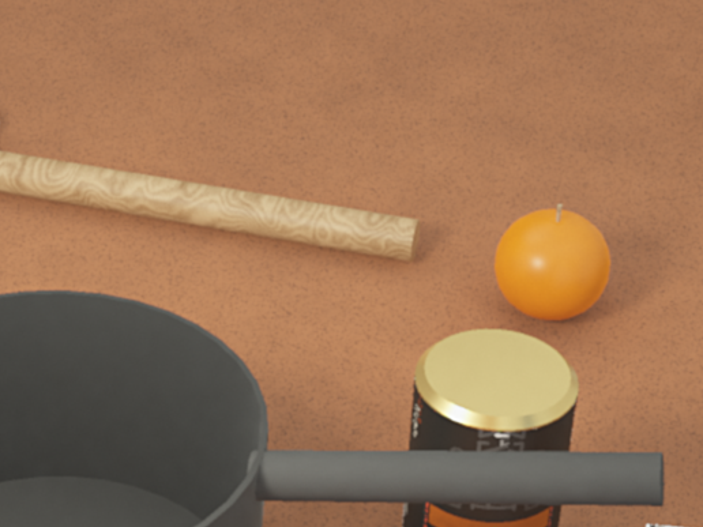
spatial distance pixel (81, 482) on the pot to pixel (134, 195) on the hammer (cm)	25
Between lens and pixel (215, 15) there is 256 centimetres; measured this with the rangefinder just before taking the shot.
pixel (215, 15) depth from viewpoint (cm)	256
